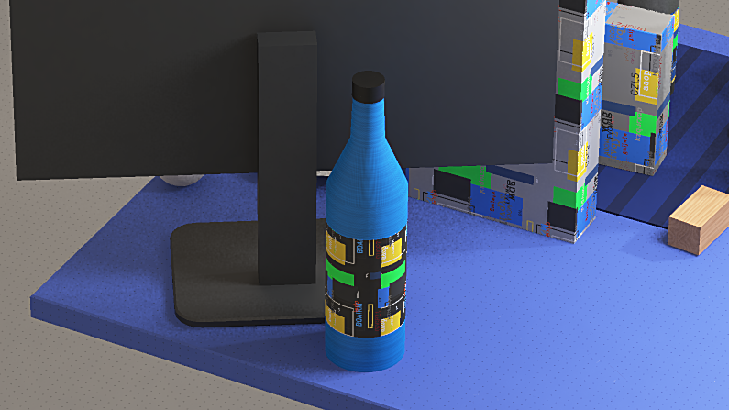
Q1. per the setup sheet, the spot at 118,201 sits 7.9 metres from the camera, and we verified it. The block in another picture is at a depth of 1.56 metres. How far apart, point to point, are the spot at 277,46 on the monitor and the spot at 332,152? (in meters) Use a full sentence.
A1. The distance from the spot at 277,46 on the monitor to the spot at 332,152 is 0.2 metres.

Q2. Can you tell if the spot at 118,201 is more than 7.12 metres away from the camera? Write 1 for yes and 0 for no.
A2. 1

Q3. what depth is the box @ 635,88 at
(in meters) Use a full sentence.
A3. The depth at the box @ 635,88 is 5.72 metres.

